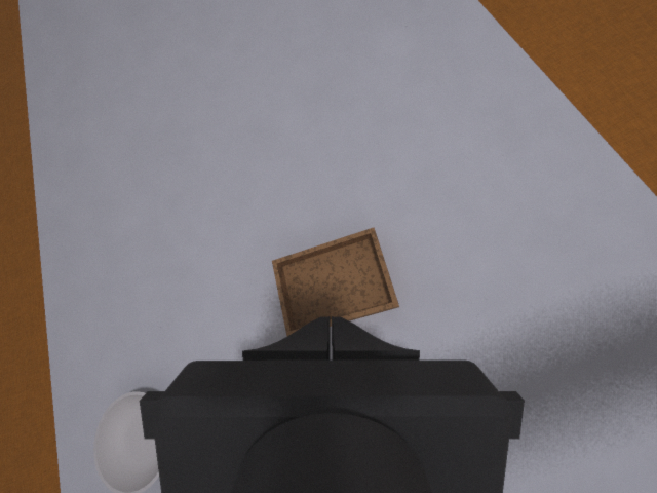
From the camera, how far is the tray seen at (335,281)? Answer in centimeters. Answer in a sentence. The tray seen at (335,281) sits about 30 centimetres away.
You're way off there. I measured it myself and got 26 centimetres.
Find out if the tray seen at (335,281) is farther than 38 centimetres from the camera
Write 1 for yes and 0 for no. 0
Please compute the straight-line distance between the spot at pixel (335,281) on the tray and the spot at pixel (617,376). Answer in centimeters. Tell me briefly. Straight line: 20 centimetres.
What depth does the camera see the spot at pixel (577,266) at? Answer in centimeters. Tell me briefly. 22 centimetres from the camera.
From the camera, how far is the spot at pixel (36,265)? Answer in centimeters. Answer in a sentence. That's 117 centimetres.
